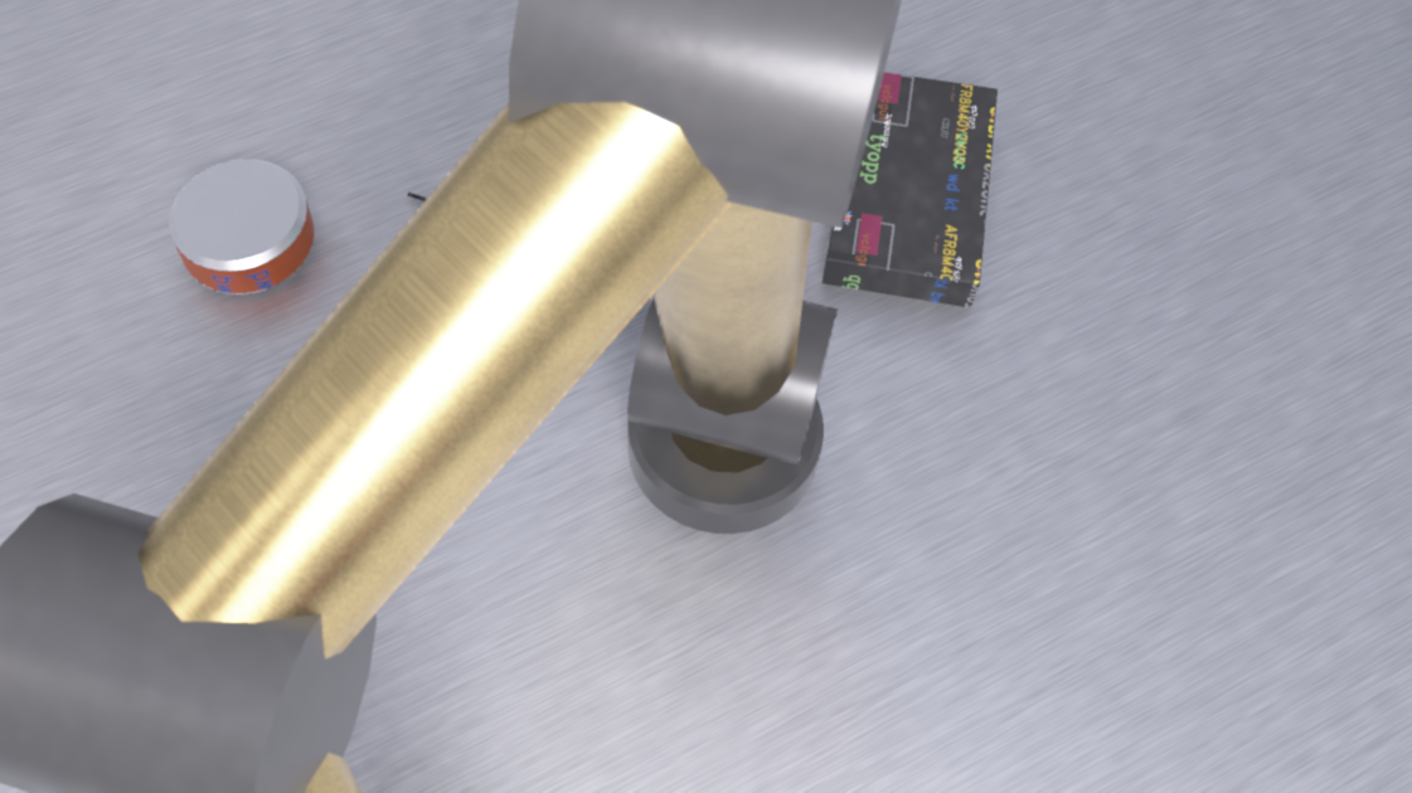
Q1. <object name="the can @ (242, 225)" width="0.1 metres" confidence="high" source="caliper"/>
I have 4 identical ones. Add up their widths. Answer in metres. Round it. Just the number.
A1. 0.4

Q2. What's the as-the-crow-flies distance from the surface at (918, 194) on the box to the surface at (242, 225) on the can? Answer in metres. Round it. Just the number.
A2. 0.51

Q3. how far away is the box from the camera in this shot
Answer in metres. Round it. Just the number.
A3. 1.12

